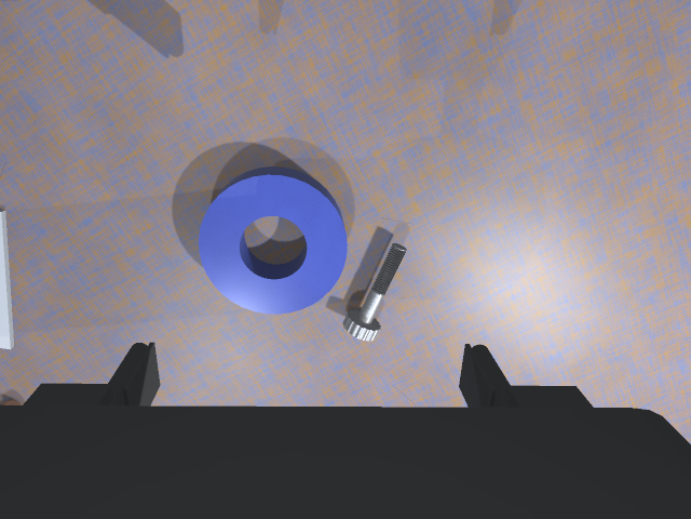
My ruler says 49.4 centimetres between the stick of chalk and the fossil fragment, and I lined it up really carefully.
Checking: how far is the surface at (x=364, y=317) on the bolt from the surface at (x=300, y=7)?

approximately 14.8 centimetres

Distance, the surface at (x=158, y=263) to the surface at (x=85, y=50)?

approximately 10.3 centimetres

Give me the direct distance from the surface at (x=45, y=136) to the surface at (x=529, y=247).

approximately 24.4 centimetres

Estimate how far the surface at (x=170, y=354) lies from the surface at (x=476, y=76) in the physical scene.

approximately 21.3 centimetres

